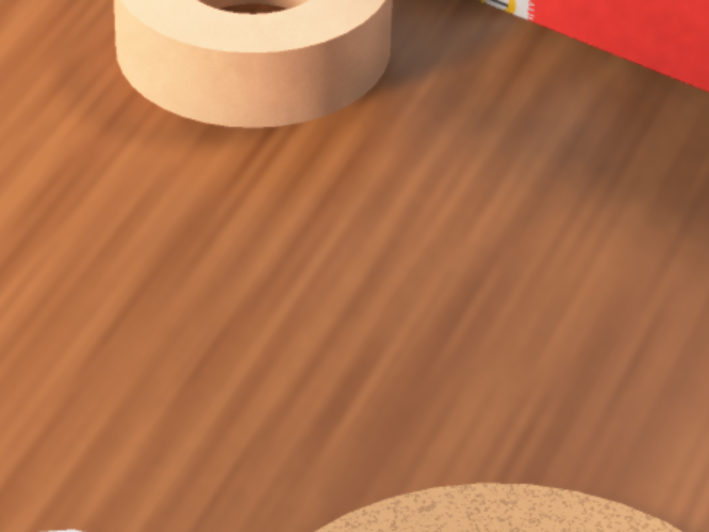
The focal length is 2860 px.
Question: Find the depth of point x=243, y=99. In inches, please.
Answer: 23 inches

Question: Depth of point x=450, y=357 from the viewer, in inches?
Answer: 21 inches

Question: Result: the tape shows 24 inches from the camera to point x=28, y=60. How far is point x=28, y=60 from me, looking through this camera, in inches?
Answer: 24 inches

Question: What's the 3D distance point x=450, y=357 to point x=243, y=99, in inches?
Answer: 3 inches

